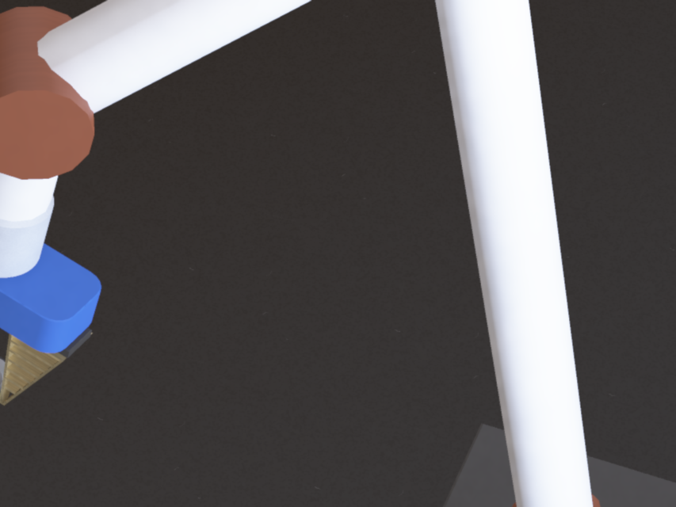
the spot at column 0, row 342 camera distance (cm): 296
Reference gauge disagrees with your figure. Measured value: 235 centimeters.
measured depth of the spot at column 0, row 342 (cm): 235
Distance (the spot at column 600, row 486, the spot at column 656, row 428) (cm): 86
